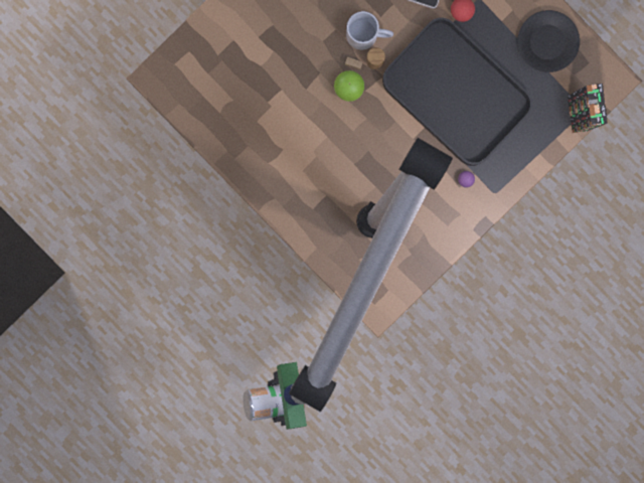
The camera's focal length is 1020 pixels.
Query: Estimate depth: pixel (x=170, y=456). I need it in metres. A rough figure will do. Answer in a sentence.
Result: Pixel (x=170, y=456) has a depth from the camera of 3.1 m.
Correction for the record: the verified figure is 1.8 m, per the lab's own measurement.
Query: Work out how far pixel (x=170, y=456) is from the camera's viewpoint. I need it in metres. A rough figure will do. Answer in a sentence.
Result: Measured from the camera, pixel (x=170, y=456) is 1.8 m away.
